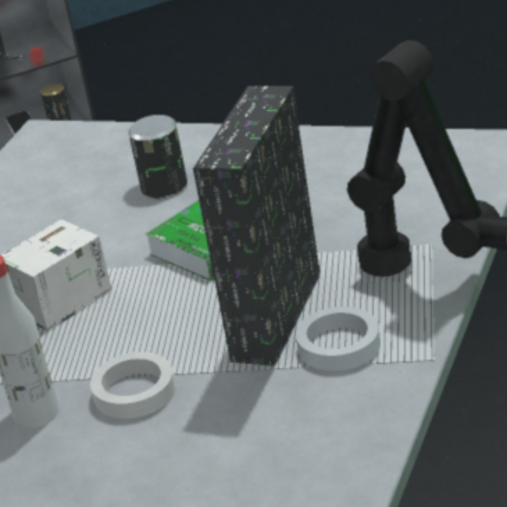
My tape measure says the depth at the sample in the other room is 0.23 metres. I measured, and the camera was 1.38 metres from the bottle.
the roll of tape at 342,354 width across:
0.08 metres
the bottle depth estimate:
1.38 metres
